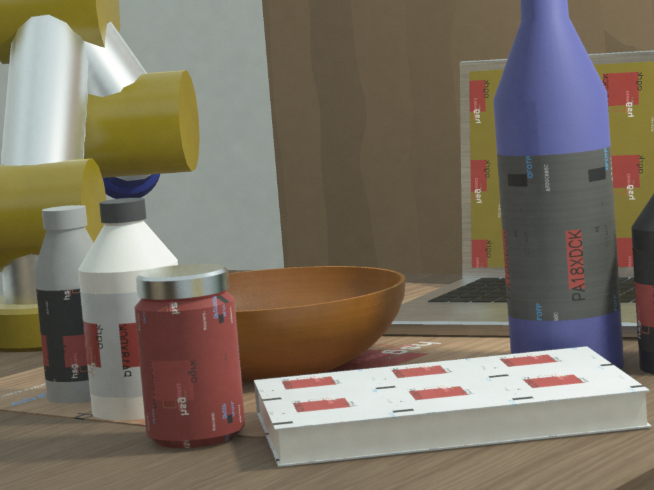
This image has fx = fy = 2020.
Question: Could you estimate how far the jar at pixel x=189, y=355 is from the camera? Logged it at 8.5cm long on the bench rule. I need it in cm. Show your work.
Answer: Physical span ≈ 8.5 cm (given)
Edge pixels: (180, 264), (197, 447)
Apparent span = √((197 − 180)² + (447 − 264)²) = 184 px
Distance = focal length × physical span / apparent span = 2020 × 8.5 / 184 = 93.3 cm
